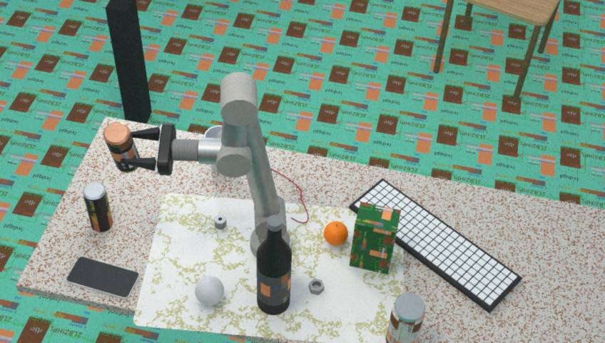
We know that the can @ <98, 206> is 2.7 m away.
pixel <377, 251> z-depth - 2.65 m
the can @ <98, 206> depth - 2.7 m
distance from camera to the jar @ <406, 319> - 2.39 m
